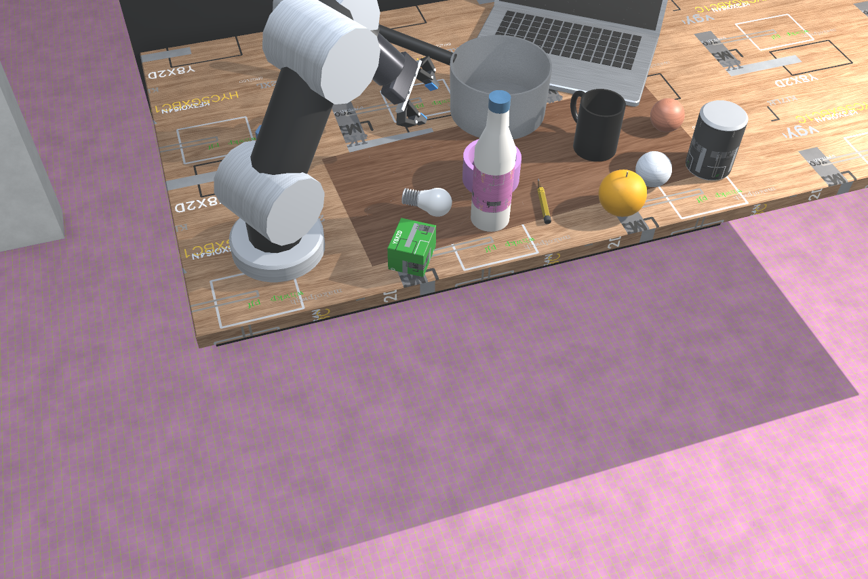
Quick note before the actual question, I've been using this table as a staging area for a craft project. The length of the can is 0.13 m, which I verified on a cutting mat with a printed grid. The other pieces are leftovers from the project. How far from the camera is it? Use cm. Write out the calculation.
Actual size = 13.0 cm (given)
Edge pixels: (703, 178), (728, 101)
Size in pixels = sqrt((728 - 703)^2 + (178 - 101)^2) = 81 px
Focal length ≈ 910 px
Distance = focal length * actual size / size in pixels = 910 * 13.0 / 81 = 146.0 cm
